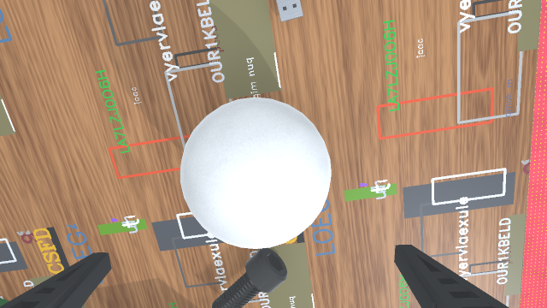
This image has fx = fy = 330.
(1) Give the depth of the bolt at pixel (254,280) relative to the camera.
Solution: 20.2 centimeters.
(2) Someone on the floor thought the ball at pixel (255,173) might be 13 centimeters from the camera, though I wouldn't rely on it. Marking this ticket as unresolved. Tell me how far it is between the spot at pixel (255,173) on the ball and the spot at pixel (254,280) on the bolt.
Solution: 10.2 centimeters.
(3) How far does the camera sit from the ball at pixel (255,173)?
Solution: 12.9 centimeters.
